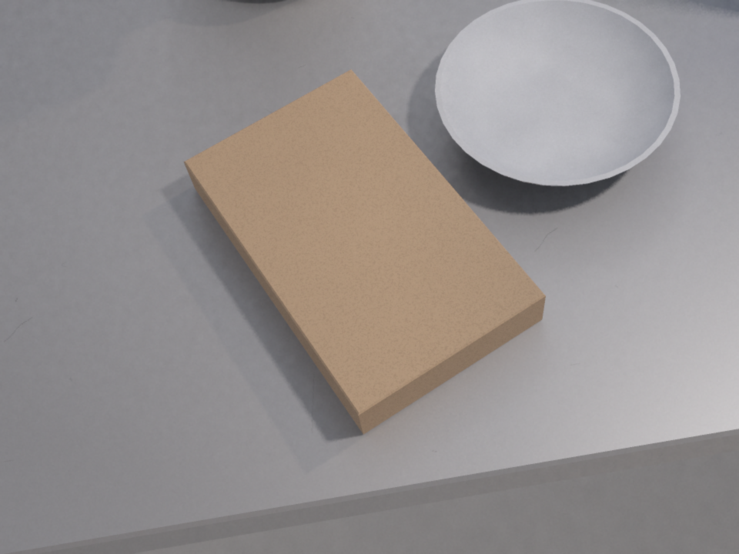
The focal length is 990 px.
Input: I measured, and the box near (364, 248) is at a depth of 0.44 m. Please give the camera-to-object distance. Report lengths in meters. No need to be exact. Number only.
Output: 0.44
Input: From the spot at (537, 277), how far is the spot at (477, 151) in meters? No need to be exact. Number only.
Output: 0.07
